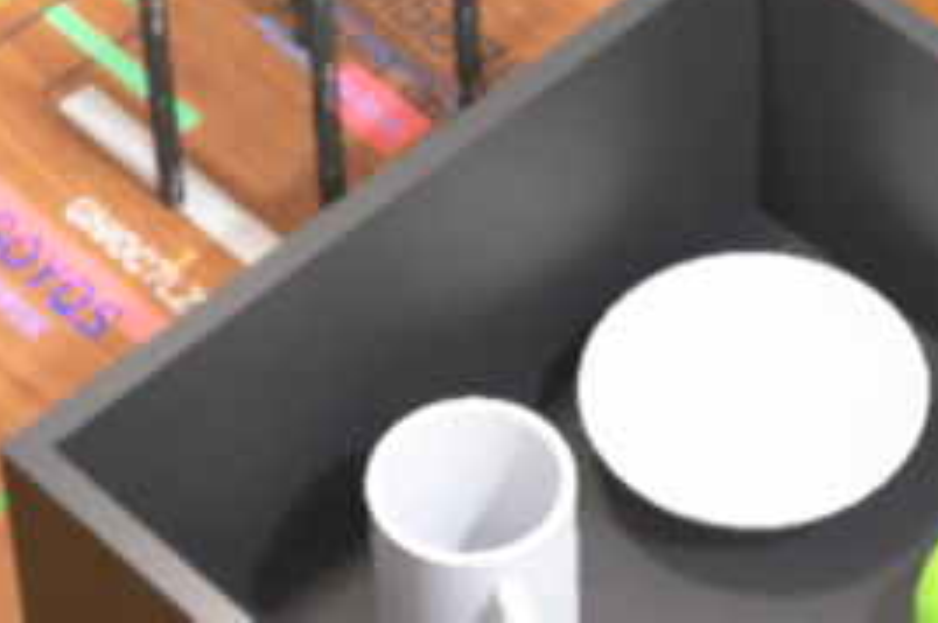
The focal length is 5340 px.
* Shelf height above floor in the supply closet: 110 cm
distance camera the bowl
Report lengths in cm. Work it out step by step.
True span ≈ 13.8 cm
Opposite edges: (582, 393), (925, 393)
Span in the image = 925 − 582 = 343 px
Depth = focal length × true span ÷ span in the image = 5340 × 13.8 ÷ 343 = 214.8 cm
